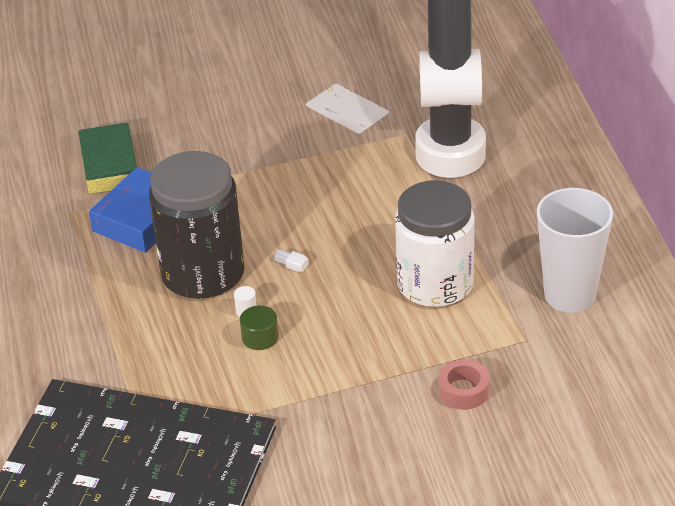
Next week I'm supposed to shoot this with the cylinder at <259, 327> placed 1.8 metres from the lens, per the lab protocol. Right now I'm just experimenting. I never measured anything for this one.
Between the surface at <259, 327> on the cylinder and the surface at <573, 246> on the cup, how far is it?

0.32 metres

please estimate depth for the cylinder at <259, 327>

1.78 metres

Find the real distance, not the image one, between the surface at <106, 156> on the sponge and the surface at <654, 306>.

0.62 metres

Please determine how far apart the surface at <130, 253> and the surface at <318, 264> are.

0.2 metres

